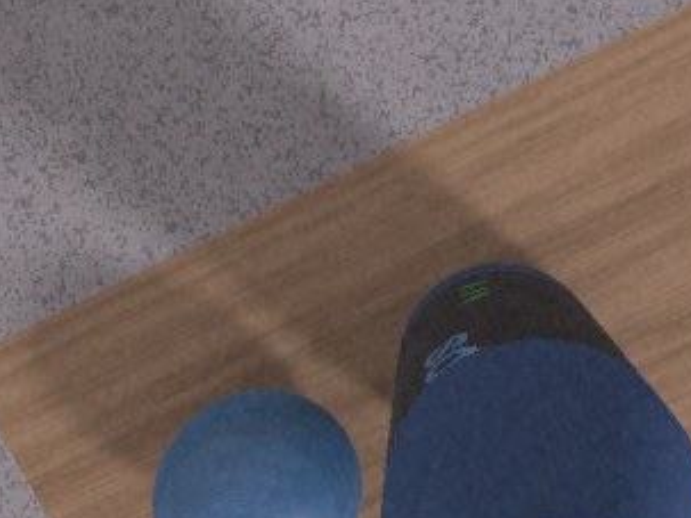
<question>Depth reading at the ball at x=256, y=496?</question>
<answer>0.23 meters</answer>
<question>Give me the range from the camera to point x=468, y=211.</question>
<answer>0.268 meters</answer>
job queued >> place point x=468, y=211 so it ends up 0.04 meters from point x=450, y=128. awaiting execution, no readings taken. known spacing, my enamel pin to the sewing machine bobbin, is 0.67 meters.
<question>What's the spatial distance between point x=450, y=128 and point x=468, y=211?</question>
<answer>0.026 meters</answer>
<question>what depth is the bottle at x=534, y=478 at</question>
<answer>0.145 meters</answer>
